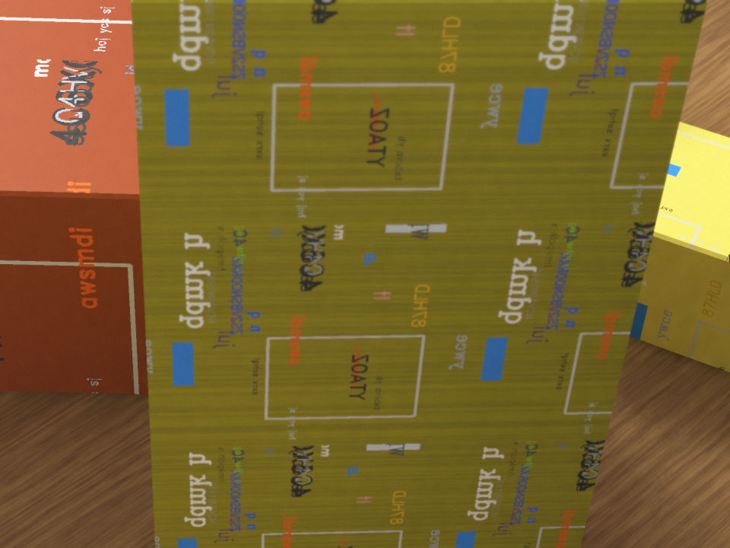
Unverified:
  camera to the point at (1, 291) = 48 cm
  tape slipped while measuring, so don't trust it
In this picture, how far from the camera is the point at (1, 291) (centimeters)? 38.8 cm.
